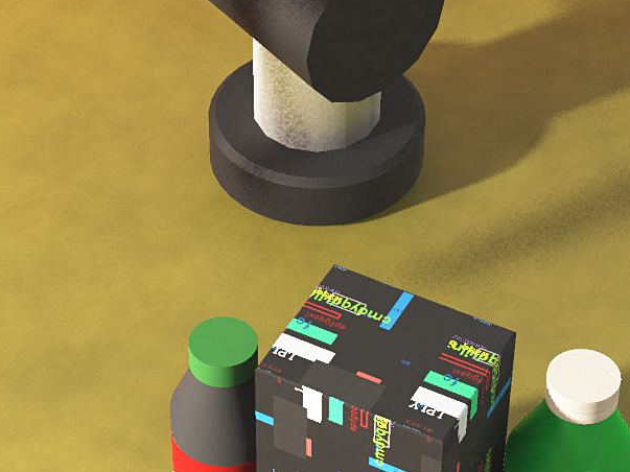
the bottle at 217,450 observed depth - 104 cm
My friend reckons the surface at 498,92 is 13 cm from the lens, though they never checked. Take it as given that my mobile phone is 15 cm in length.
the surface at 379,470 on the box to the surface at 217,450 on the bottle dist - 10 cm
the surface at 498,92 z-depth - 136 cm
